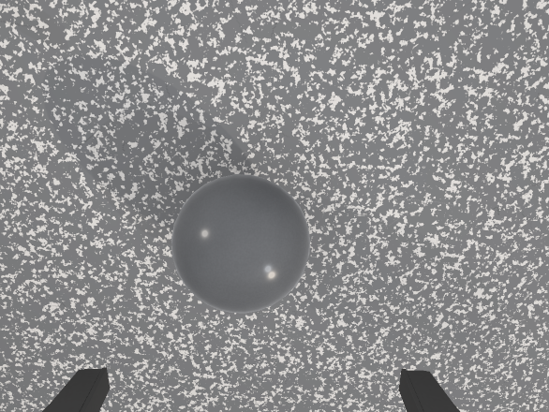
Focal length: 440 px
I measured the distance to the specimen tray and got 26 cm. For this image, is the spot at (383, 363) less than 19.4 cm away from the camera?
No.
